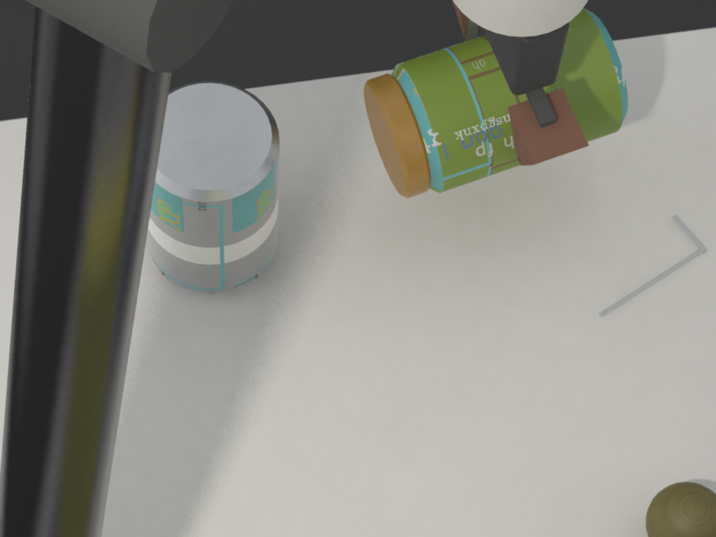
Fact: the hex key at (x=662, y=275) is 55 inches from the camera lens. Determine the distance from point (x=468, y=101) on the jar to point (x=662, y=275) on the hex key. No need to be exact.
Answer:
8 inches.
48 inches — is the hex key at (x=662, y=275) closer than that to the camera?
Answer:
No.
